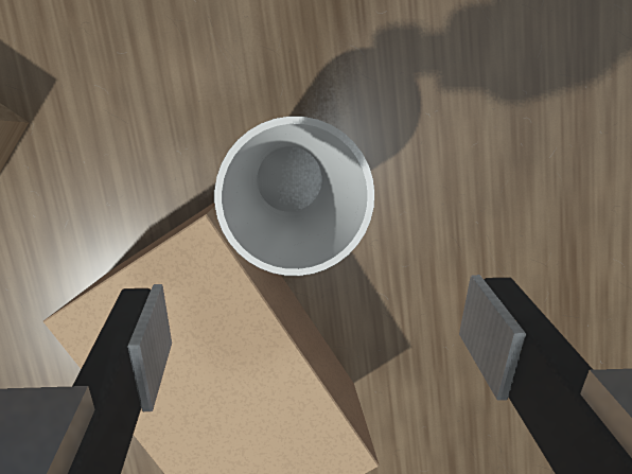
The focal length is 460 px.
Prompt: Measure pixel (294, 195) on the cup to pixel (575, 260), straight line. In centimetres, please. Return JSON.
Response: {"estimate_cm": 20}

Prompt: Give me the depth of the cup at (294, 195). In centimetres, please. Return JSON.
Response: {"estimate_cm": 31}

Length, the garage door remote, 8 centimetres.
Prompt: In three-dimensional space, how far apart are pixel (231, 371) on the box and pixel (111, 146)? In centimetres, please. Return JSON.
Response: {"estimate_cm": 17}

